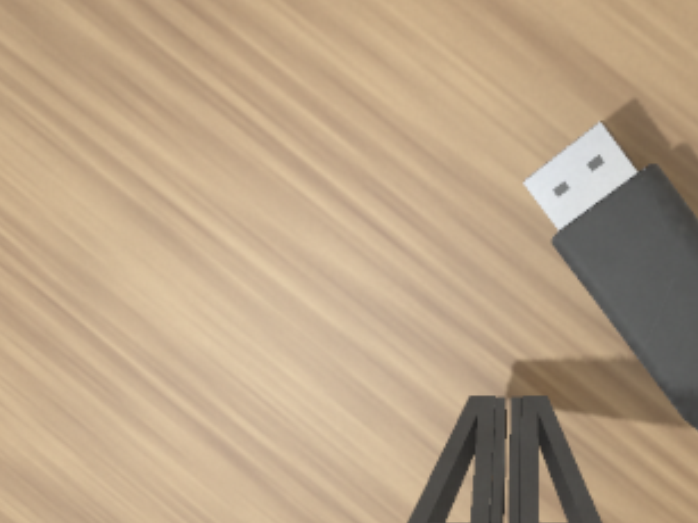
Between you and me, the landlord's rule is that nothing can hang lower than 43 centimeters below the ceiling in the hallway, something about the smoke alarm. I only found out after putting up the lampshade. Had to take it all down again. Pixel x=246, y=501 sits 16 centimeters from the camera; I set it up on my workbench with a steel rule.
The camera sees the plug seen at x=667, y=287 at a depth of 10.8 centimeters.
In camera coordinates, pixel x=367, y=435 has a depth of 14.5 centimeters.
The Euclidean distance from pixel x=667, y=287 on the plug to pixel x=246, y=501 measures 9.1 centimeters.
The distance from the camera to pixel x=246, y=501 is 16 centimeters.
